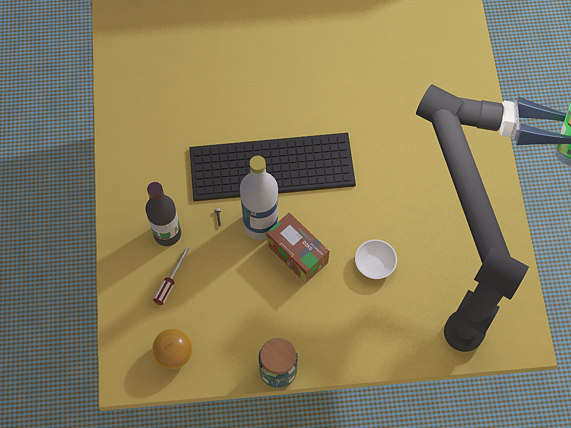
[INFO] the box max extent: 0.13 m.
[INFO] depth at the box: 2.02 m.
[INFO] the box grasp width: 0.08 m.
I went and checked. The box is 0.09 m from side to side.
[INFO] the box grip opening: 0.09 m.
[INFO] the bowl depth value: 2.23 m.
